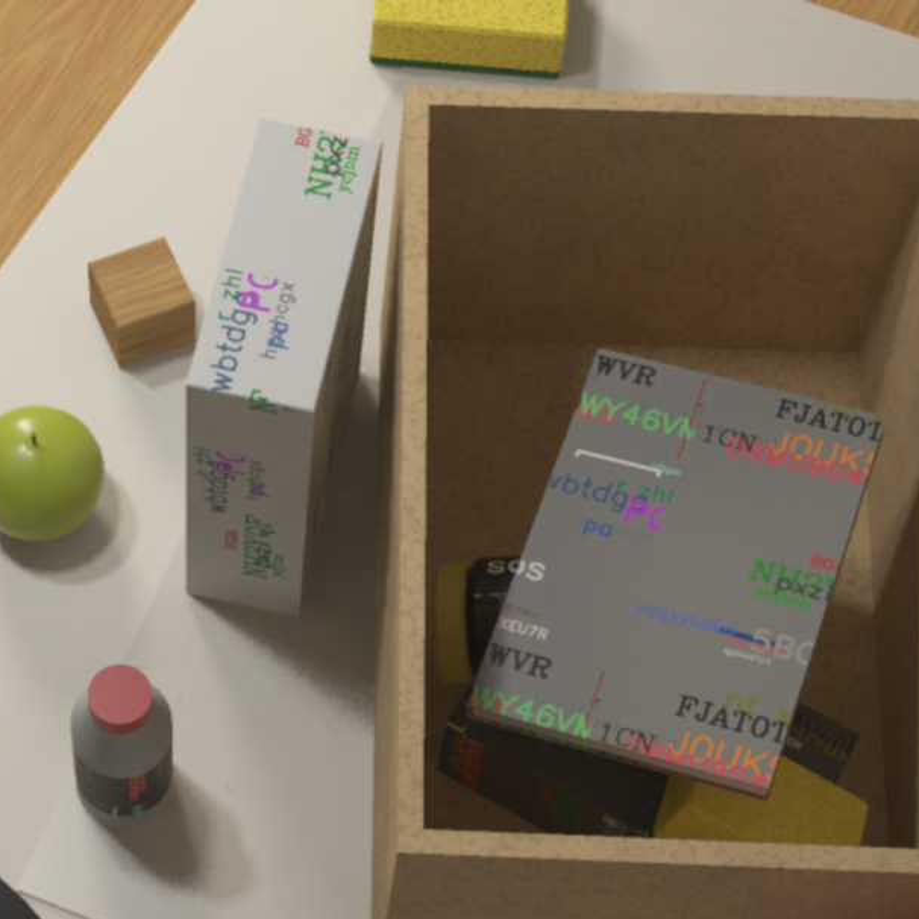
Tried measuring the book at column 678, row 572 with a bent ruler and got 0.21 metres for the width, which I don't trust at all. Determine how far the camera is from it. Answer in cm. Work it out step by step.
True size ≈ 13.8 cm
Edge pixels: (533, 522), (826, 614)
Size in pixels = √((826 - 533)² + (614 - 522)²) = 307 px
Focal length ≈ 3110 px
Distance from the camera = focal length · true size / size in pixels = 3110 · 13.8 / 307 = 139.8 cm
